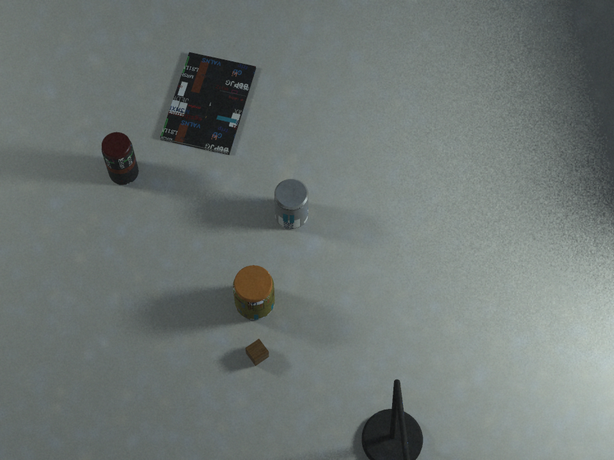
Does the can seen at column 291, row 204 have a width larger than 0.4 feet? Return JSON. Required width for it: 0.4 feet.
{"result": false}
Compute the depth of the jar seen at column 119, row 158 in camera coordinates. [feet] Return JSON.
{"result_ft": 8.3}
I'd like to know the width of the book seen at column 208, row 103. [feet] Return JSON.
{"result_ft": 0.5}
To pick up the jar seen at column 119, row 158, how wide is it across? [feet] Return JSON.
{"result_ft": 0.2}
